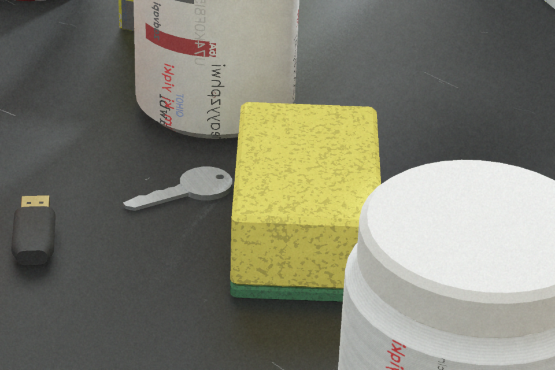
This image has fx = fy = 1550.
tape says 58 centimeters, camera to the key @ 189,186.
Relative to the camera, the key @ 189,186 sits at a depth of 58 centimeters.
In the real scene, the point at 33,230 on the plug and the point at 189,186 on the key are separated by 6.6 centimeters, point to point.
